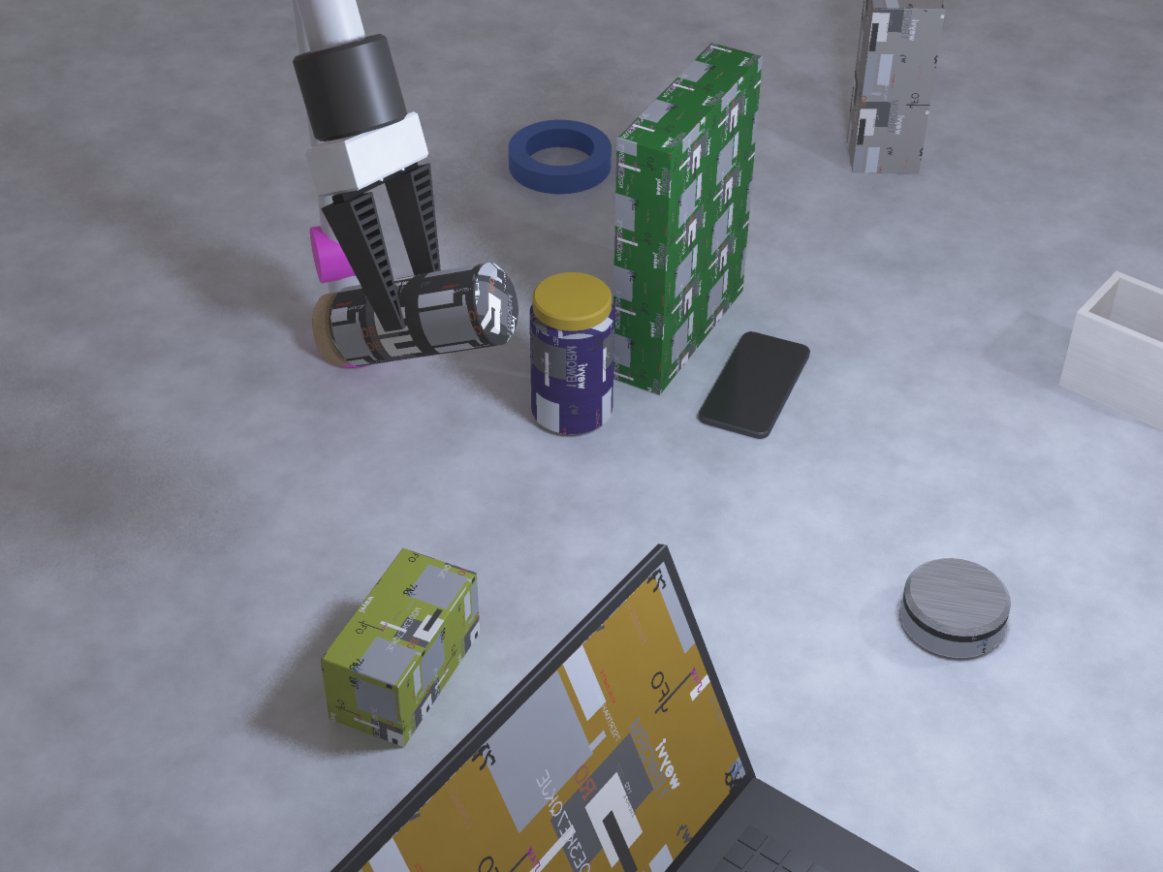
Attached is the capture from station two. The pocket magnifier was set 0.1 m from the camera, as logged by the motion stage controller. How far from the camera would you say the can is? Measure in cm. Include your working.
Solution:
Physical size ~ 8.3 cm
Edges: (902, 597), (1007, 618)
Size in pixels = sqrt((1007 - 902)**2 + (618 - 597)**2) = 107 px
Focal length ~ 1720 px
Distance from the camera = focal length * physical size / size in pixels = 1720 * 8.3 / 107 = 133.4 cm
